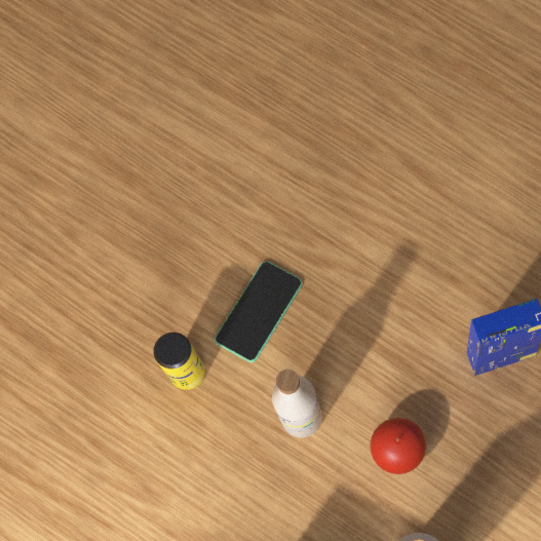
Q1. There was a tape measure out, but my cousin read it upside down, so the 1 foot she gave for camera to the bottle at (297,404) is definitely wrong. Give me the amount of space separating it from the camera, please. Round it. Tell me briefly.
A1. The depth at the bottle at (297,404) is 6 feet.

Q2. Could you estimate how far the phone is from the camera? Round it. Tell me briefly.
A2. The depth of the phone is 7 feet.

